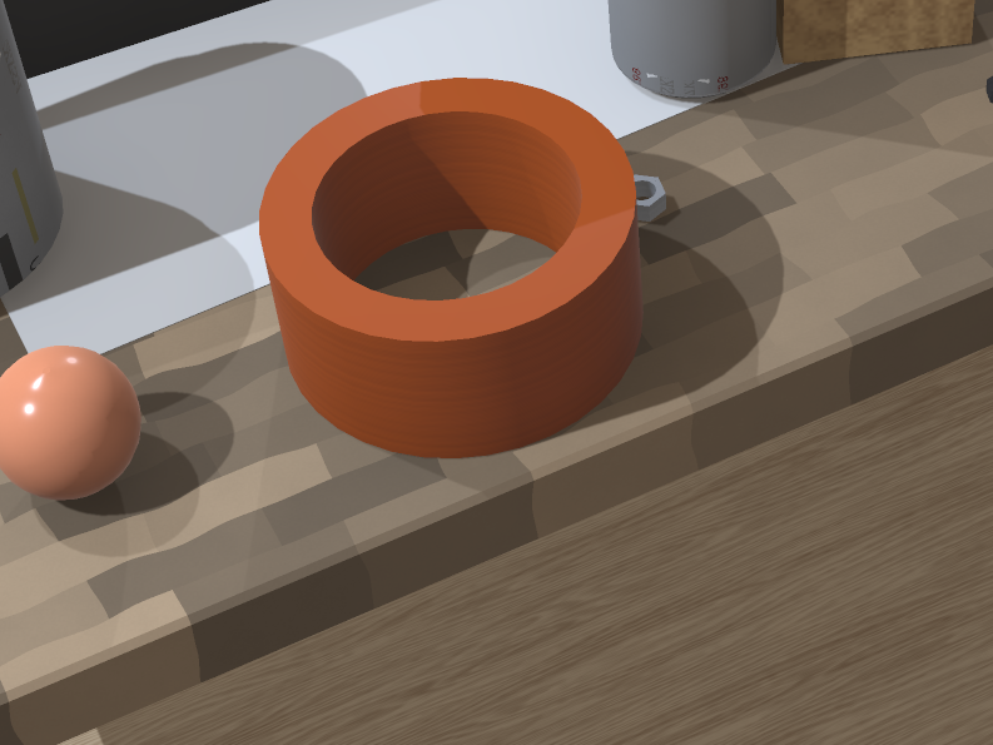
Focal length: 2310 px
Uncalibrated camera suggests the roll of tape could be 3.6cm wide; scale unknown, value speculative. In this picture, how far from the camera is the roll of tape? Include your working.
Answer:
Physical span: about 10.1 cm
Opposite edges: (271, 286), (638, 249)
Span in the image = sqrt((638 - 271)^2 + (286 - 249)^2) = 369 px
Depth = focal length * physical span / span in the image = 2310 * 10.1 / 369 = 63.2 cm
